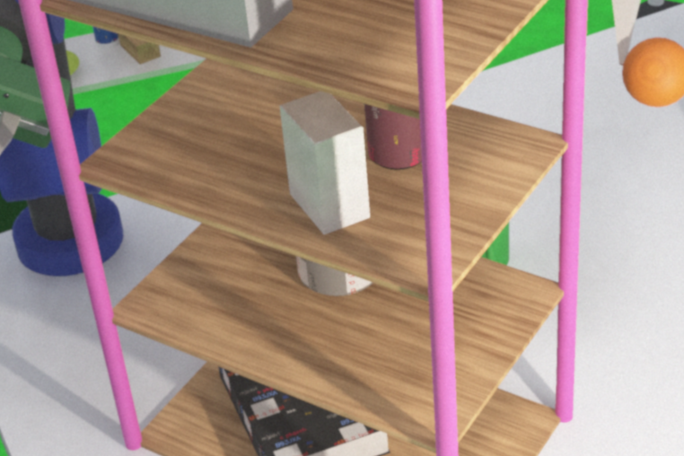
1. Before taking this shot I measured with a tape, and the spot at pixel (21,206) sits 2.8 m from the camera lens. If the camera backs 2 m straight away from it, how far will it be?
4.8 m.
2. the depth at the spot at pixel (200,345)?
~1.345 m.
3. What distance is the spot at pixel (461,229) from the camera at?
~1.179 m.
